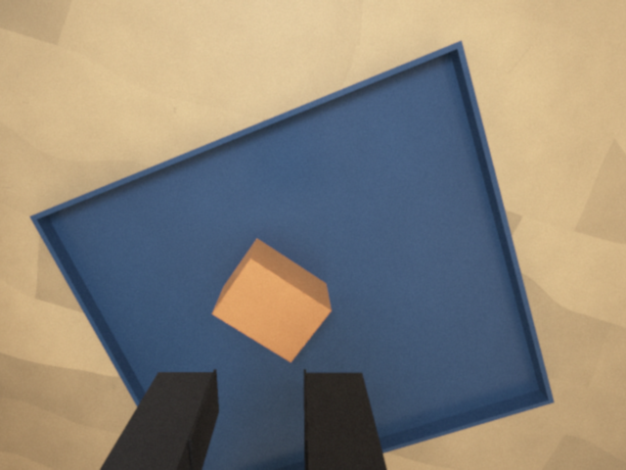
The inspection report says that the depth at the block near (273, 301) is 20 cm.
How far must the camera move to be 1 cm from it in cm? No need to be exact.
19 cm
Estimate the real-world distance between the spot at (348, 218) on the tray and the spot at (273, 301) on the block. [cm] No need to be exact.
6 cm
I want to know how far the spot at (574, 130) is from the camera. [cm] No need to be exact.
22 cm
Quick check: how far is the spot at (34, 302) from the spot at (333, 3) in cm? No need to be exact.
23 cm
